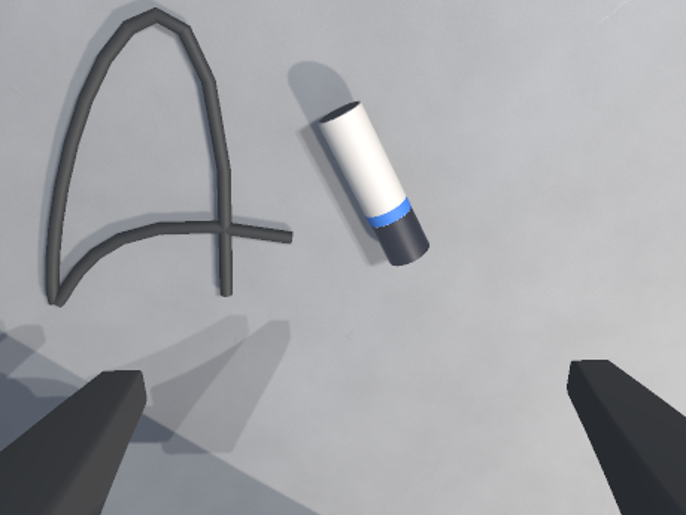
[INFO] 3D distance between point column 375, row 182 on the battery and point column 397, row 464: 15.5 centimeters.
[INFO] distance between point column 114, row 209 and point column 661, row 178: 22.6 centimeters.
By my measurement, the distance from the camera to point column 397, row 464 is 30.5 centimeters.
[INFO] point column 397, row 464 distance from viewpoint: 30.5 centimeters.
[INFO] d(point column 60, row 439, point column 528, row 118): 19.3 centimeters.
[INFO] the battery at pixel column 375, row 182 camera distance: 22.4 centimeters.
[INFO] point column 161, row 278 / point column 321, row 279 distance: 6.9 centimeters.
